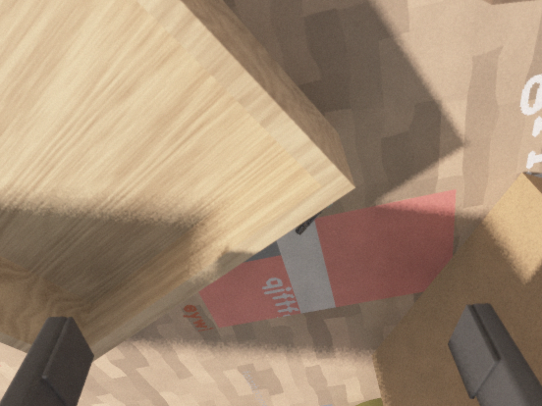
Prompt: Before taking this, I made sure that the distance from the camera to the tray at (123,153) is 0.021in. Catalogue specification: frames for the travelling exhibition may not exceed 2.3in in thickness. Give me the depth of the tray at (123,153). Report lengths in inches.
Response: I think there's been a mix-up: it looks like 5in, not 0.021in.

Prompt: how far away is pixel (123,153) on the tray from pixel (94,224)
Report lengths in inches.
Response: approx 1.3in

